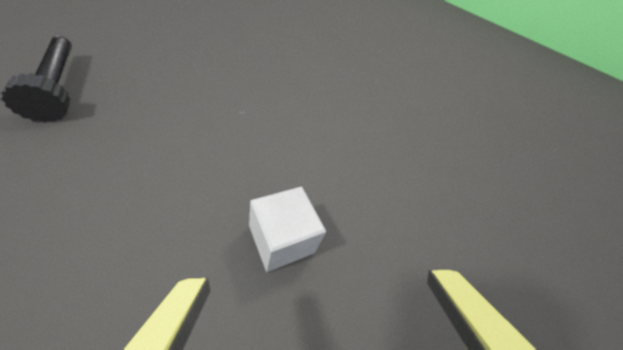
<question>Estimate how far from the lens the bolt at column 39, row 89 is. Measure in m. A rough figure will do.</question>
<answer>0.16</answer>
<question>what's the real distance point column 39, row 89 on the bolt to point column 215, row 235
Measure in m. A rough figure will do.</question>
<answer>0.14</answer>
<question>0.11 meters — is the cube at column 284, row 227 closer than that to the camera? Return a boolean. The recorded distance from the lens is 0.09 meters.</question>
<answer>true</answer>
